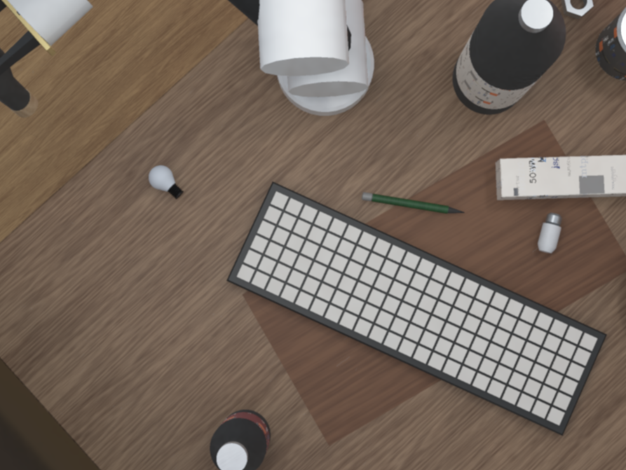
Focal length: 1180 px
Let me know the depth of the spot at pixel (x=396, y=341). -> 1.39 m.
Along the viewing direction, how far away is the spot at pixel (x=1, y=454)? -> 1.23 m.
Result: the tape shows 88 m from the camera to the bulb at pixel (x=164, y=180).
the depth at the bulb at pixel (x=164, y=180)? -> About 1.39 m, going by the photo. Is 88 m a typo?
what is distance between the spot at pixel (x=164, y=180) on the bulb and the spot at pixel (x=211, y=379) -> 0.24 m.
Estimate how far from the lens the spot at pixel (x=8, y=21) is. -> 2.3 m.
